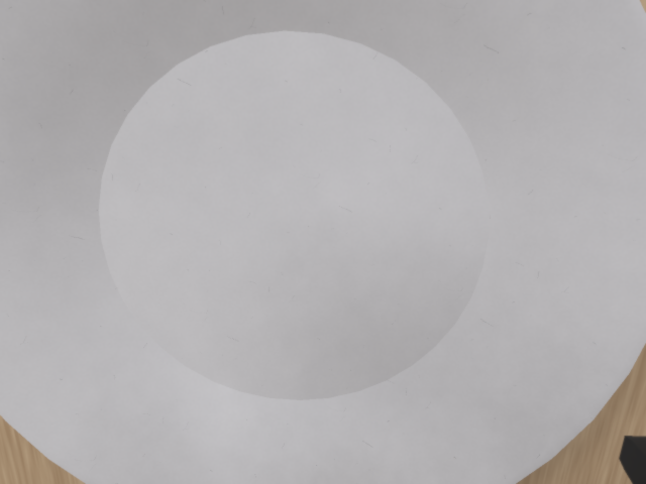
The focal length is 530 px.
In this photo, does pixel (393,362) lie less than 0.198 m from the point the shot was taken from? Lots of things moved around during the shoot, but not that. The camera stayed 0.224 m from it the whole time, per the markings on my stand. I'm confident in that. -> no
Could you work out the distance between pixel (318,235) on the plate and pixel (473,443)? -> approx. 0.107 m
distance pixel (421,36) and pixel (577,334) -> approx. 0.122 m
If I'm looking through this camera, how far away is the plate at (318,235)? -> approx. 0.205 m
